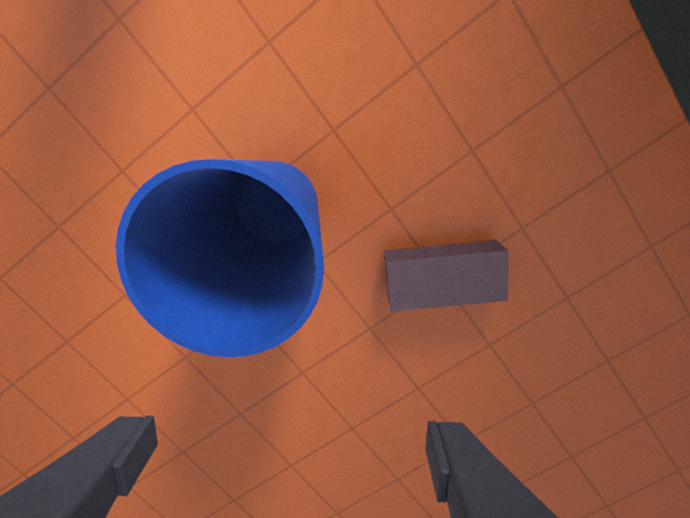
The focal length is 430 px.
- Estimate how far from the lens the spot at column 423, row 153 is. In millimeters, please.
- 251 mm
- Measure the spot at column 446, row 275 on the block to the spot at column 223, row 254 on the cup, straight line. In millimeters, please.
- 126 mm
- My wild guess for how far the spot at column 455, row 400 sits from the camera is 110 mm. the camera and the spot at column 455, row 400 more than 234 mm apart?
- yes
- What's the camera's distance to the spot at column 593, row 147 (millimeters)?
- 248 mm
